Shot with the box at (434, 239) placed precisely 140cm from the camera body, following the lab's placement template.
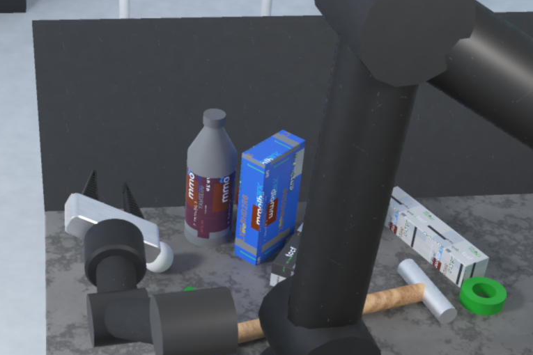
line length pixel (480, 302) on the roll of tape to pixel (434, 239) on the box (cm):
12
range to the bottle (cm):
136
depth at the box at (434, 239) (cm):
140
